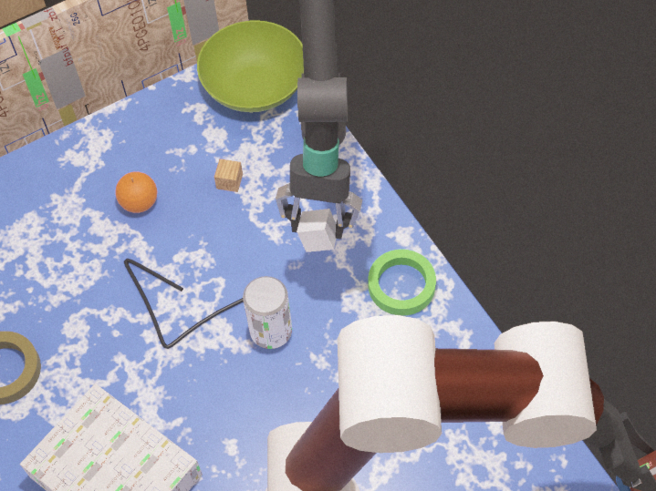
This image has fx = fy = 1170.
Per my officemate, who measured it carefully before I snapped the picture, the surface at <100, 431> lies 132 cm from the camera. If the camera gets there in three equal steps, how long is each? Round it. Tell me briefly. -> That comes to 44 cm.
